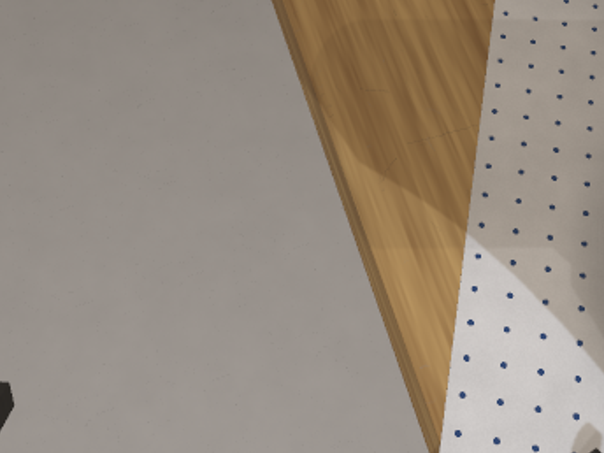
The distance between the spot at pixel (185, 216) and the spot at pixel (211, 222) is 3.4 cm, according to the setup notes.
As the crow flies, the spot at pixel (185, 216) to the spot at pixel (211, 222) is 3.4 cm.
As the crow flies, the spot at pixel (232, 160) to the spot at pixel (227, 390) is 30.3 cm.
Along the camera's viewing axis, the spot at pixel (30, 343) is 93.8 cm out.
